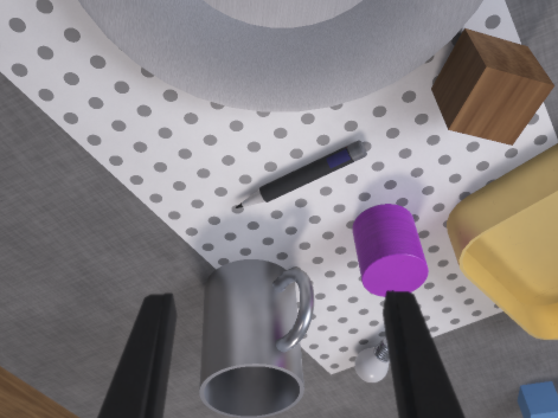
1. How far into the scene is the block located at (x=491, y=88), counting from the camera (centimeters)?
Approximately 32.5 centimeters
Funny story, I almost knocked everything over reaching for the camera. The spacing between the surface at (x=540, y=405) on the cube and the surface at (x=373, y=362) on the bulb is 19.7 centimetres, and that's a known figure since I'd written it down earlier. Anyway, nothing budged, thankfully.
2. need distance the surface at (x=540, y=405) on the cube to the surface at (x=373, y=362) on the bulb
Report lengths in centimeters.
19.7 centimeters
